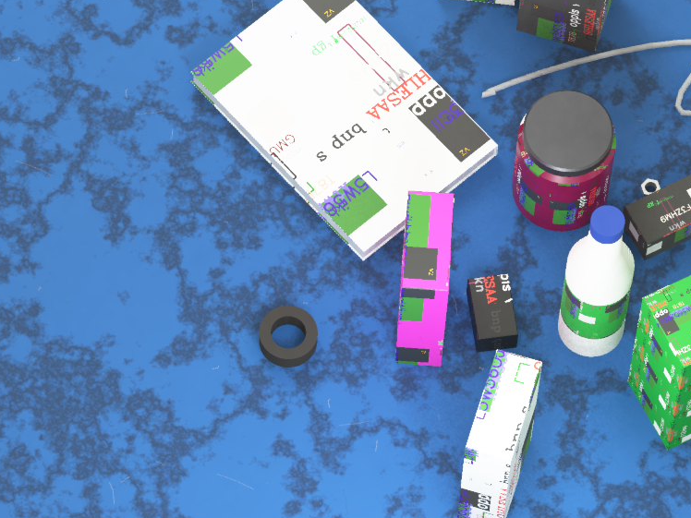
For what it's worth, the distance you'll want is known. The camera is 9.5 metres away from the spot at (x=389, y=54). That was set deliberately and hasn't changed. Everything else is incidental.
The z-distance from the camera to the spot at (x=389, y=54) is 9.5 metres.
